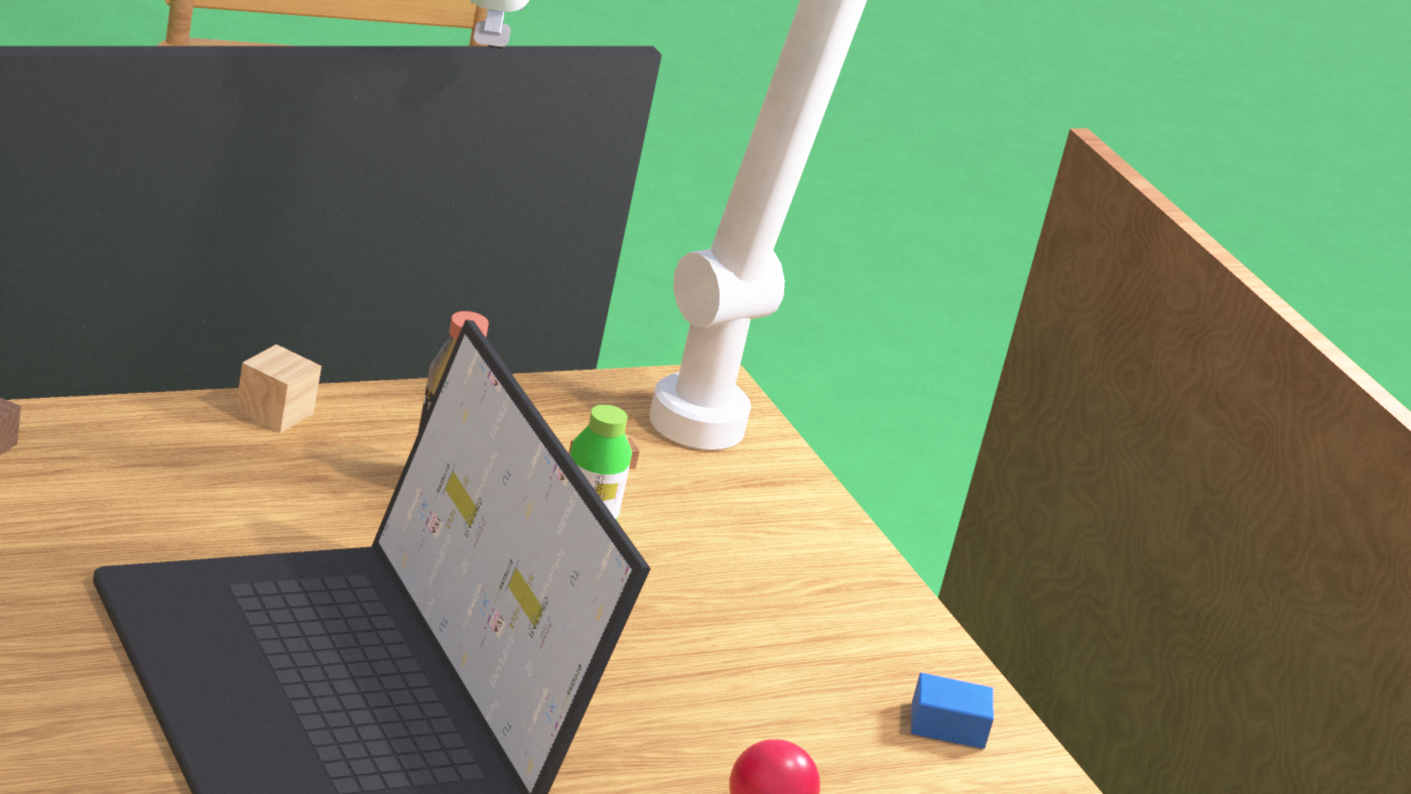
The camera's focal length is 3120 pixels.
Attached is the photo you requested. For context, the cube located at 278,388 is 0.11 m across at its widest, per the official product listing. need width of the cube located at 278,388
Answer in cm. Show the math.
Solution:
Physical size: about 11.0 cm (from the question)
There's nothing to calculate: the width is 11.0 cm.
